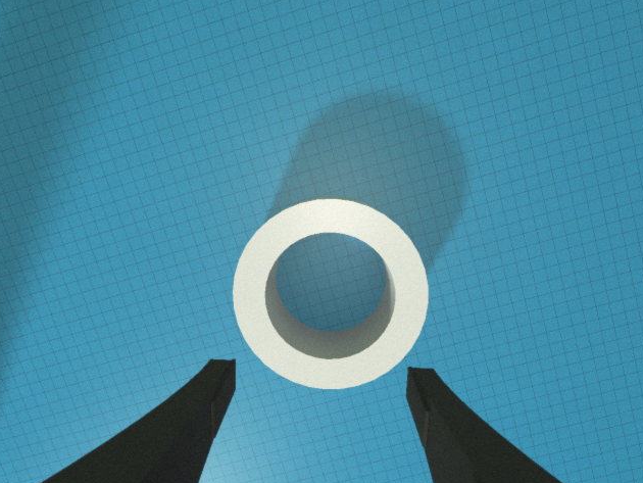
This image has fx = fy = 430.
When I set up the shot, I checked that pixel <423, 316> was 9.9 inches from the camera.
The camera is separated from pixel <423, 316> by 9.9 inches.
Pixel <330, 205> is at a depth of 9.6 inches.
